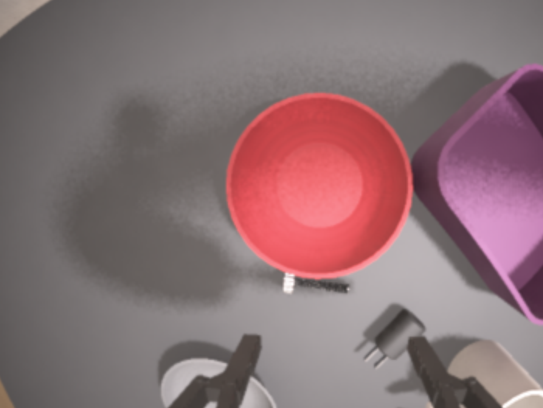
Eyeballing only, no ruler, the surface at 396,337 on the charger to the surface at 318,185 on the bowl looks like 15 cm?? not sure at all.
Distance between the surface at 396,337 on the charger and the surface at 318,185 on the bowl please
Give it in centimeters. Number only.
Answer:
13.4
